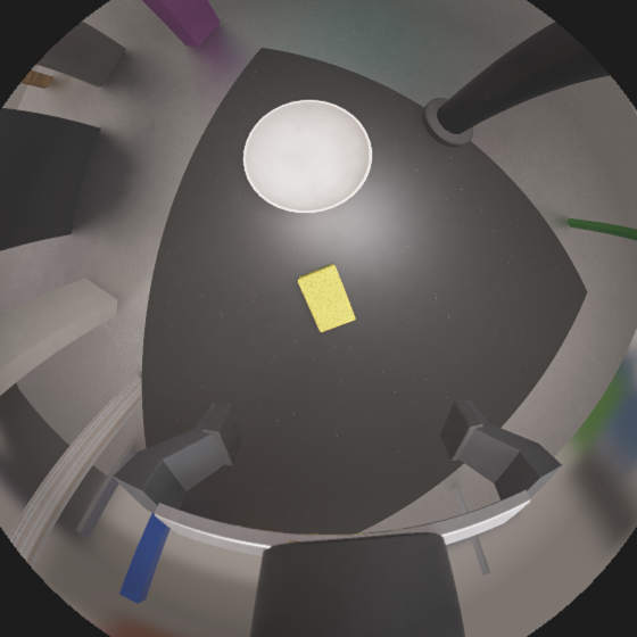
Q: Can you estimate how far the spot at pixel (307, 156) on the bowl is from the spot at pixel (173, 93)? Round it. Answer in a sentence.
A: Going straight from the spot at pixel (307, 156) on the bowl to the spot at pixel (173, 93) covers 1.23 meters.
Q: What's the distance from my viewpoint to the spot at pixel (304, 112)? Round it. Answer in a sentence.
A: The distance between the lens and the spot at pixel (304, 112) is 0.23 meters.
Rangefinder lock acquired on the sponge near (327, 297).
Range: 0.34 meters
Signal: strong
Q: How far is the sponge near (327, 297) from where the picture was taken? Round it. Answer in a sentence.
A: Measured from the camera, the sponge near (327, 297) is 0.34 meters away.
